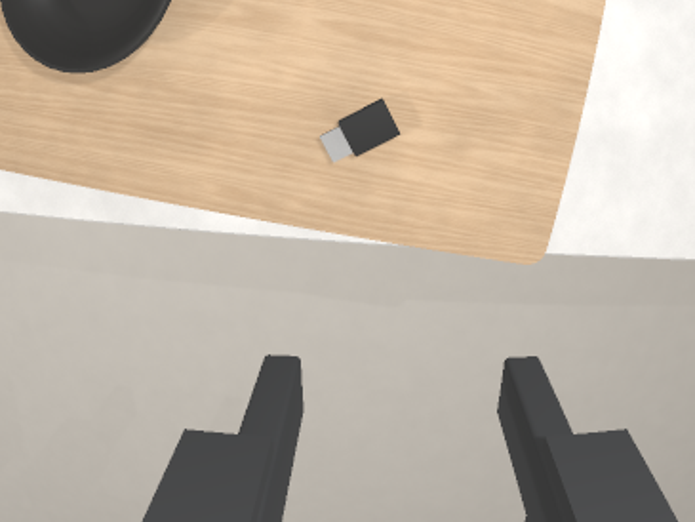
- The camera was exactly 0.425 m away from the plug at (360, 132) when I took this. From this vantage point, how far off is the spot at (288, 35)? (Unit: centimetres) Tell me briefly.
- Depth: 41 centimeters.
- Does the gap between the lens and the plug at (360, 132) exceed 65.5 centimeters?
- no
